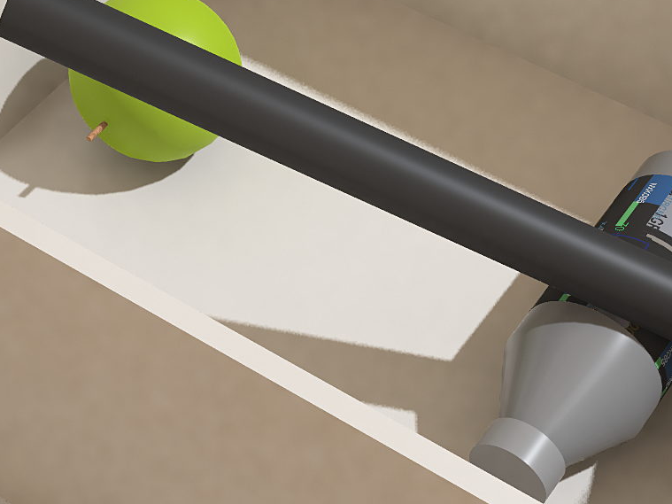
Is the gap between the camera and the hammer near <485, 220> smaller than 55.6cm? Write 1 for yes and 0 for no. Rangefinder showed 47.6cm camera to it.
1
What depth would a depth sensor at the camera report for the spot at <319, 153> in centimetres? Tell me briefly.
Depth: 47.3cm.
